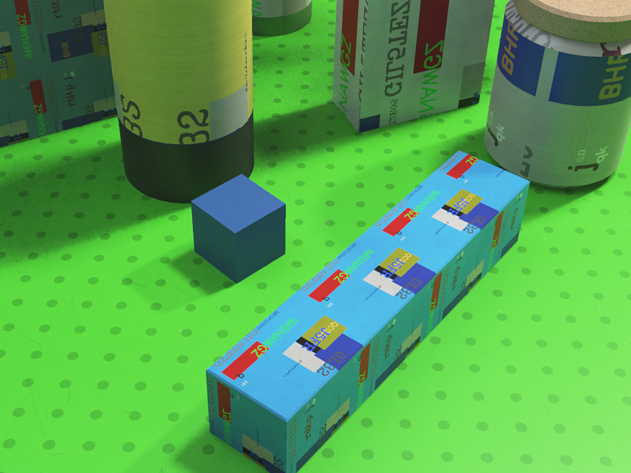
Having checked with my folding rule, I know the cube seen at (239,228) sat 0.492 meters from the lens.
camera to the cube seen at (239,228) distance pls 0.492 meters.
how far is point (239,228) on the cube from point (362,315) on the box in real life Roughly 0.088 meters.
